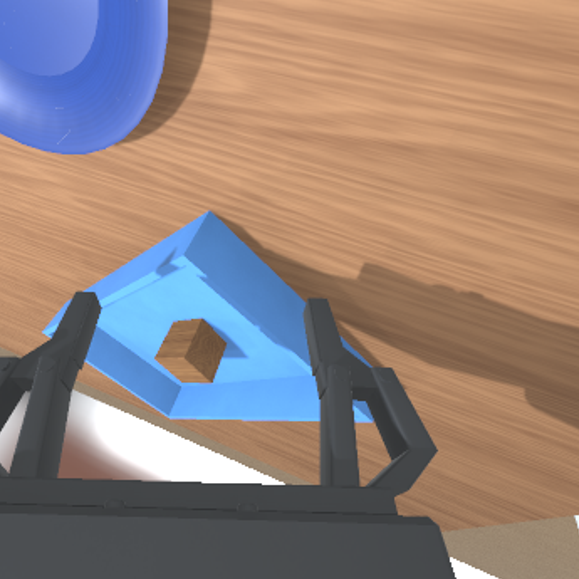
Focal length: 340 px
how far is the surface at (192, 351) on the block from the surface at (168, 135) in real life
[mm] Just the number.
147
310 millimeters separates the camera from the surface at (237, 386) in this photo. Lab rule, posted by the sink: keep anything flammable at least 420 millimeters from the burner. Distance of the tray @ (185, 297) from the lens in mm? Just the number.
228
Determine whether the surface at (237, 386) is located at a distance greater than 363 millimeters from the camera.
no
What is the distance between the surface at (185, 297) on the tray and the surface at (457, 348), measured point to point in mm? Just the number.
158
